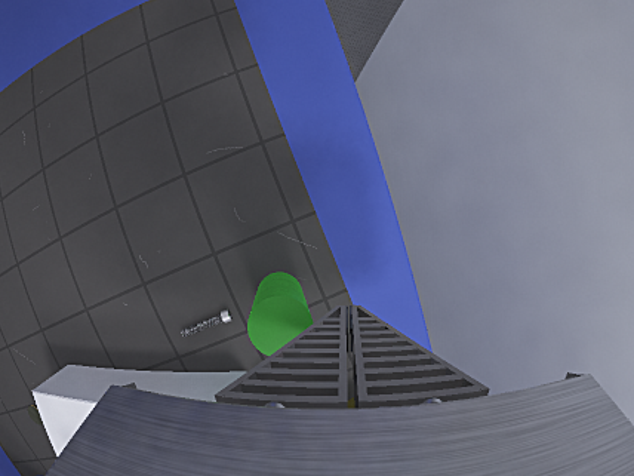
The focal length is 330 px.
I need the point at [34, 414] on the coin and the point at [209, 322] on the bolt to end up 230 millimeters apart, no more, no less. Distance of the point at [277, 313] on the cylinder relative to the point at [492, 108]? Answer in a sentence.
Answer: Between the point at [277, 313] on the cylinder and the point at [492, 108], the distance is 494 millimeters.
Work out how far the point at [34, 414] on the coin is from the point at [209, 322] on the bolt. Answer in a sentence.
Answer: The 3D distance between the point at [34, 414] on the coin and the point at [209, 322] on the bolt comes to 199 millimeters.
